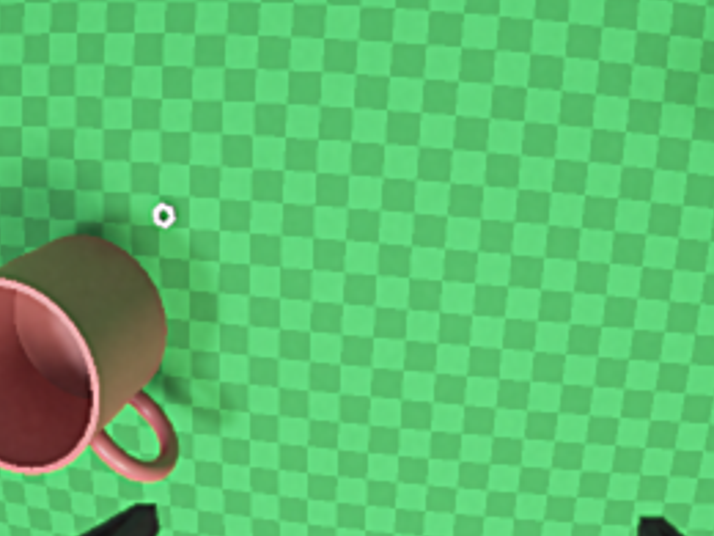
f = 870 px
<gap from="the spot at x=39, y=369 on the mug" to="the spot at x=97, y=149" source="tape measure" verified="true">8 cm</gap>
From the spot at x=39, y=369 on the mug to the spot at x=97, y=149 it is 8 cm.
